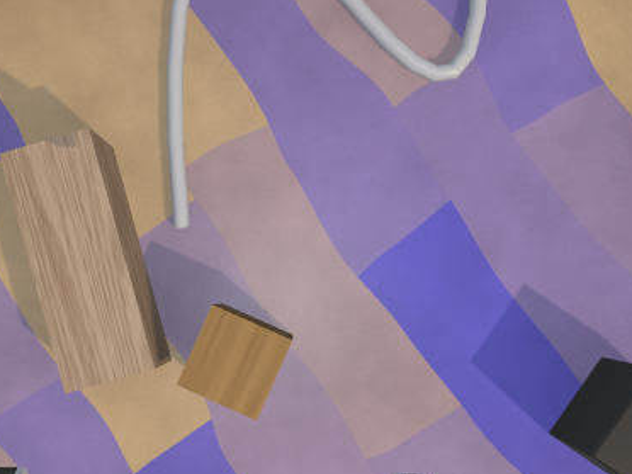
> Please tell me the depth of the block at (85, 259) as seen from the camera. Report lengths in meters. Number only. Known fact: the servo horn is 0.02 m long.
0.234
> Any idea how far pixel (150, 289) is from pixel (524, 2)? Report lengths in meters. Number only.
0.202
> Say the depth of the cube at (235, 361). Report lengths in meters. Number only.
0.23
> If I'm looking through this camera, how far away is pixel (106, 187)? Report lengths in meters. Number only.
0.238
